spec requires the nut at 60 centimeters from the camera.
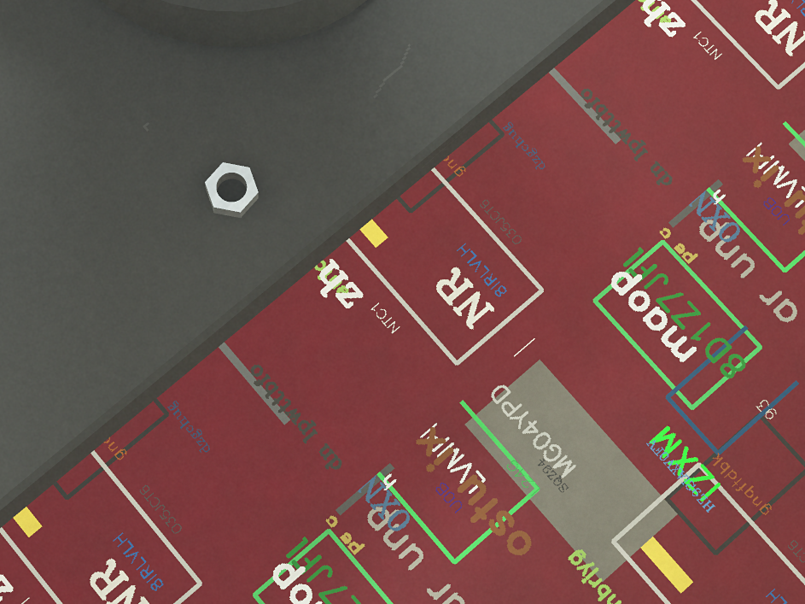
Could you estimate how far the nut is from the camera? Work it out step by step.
Physical span ≈ 1.3 cm
Opposite edges: (209, 197), (254, 182)
Span in pixels = √((254 - 209)² + (197 - 182)²) = 47 px
Focal length ≈ 1620 px
Depth = focal length × physical span / span in pixels = 1620 × 1.3 / 47 = 44.8 cm
